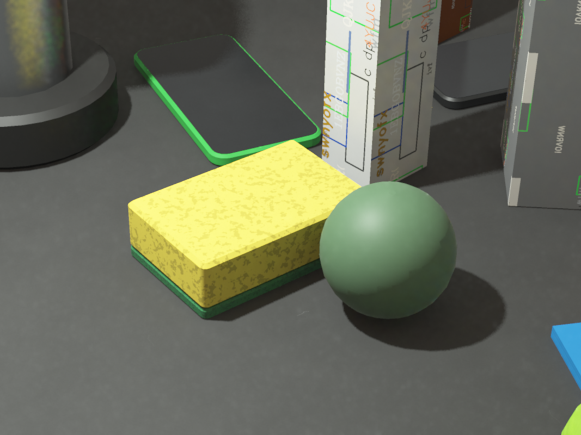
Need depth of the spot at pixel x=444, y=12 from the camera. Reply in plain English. Close to 0.878 m.
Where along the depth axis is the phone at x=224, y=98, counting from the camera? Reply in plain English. It's roughly 0.805 m from the lens.
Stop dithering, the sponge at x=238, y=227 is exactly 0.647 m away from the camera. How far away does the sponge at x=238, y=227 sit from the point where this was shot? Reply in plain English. The stated value is 0.647 m.
